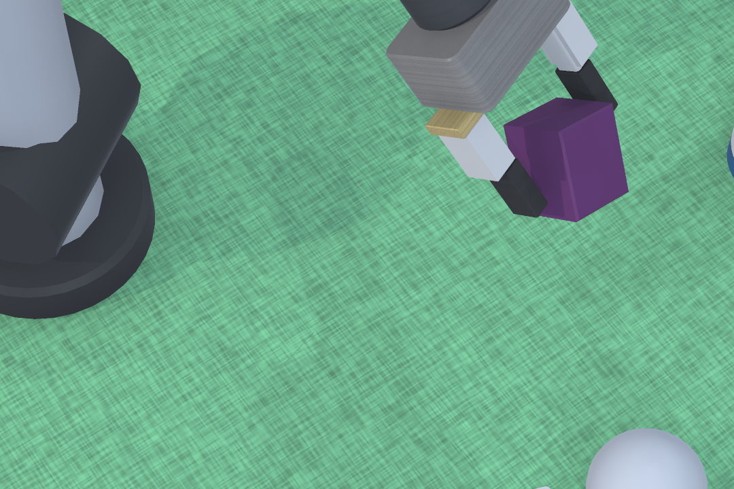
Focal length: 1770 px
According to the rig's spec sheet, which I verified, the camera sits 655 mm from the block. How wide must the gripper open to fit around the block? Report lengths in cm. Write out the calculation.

Depth = 65.5 cm, as given
Opposite edges: (530, 176), (618, 135)
Span in pixels = √((618 − 530)² + (176 − 135)²) = 97 px
Real span = depth × span in pixels ÷ focal length = 65.5 × 97 ÷ 1770 = 3.6 cm
